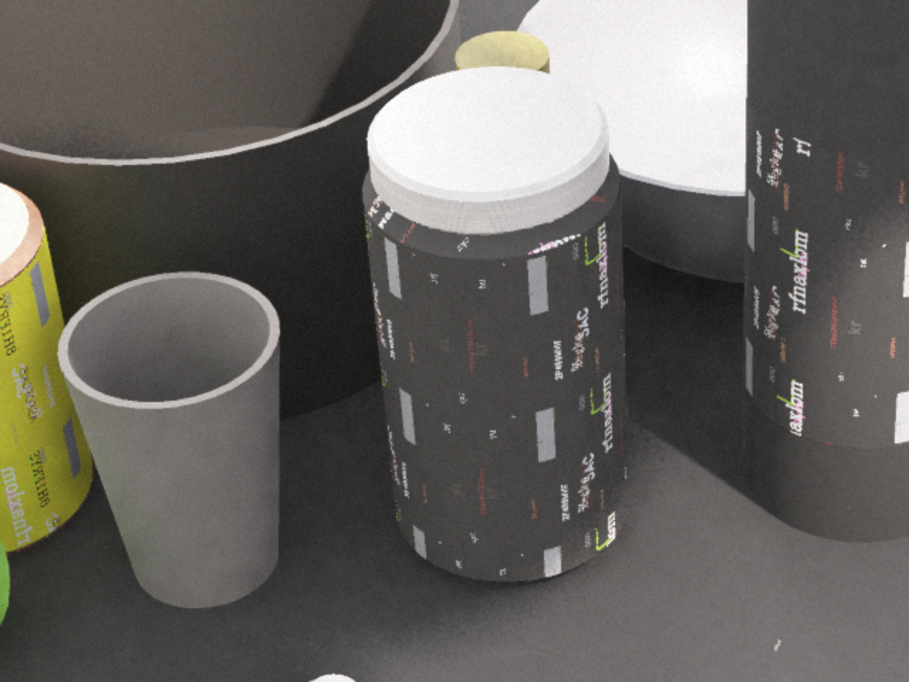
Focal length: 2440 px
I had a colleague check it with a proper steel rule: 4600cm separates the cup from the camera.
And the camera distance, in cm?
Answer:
About 73.4cm, going by the photo. Is 4600cm a typo?
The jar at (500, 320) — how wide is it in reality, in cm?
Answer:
7.5cm
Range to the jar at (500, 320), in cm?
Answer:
71.2cm
